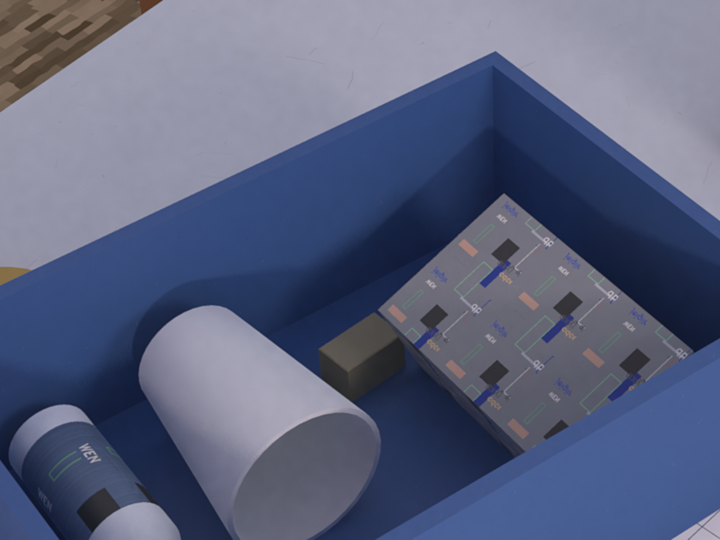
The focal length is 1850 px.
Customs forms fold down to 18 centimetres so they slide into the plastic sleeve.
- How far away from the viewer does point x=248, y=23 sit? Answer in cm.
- 130.7 centimetres
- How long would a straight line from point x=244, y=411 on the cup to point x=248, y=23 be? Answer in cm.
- 46.6 centimetres
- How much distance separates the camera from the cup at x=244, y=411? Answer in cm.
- 91.1 centimetres
